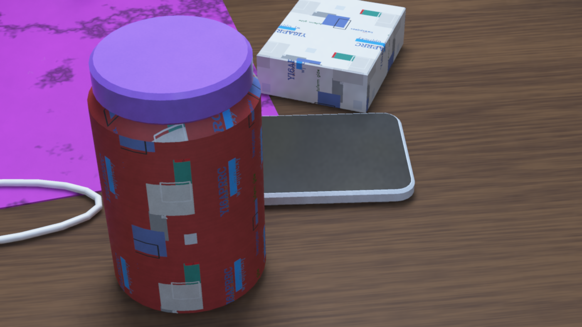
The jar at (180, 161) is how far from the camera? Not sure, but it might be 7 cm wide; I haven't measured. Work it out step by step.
Actual size ≈ 7.2 cm
Endpoints: (97, 167), (263, 161)
Size in pixels = sqrt((263 - 97)^2 + (167 - 161)^2) = 166 px
Focal length ≈ 950 px
Depth = focal length * actual size / size in pixels = 950 * 7.2 / 166 = 41.2 cm
